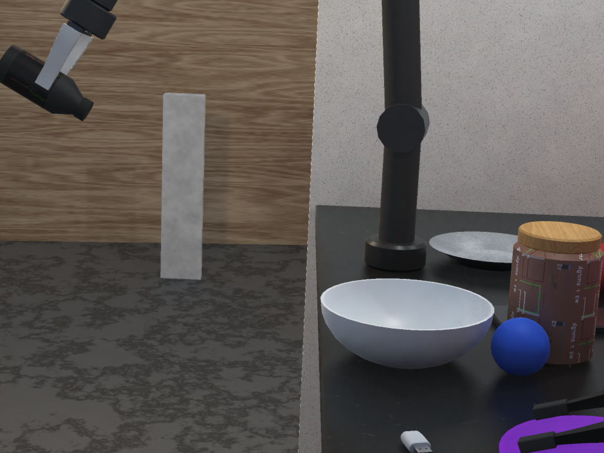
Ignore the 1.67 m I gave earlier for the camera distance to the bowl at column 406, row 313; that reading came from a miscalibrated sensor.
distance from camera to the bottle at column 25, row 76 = 1.51 m.
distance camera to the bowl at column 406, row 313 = 1.22 m.
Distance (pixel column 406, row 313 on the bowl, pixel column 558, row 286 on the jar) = 0.18 m.
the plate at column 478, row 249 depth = 1.58 m.
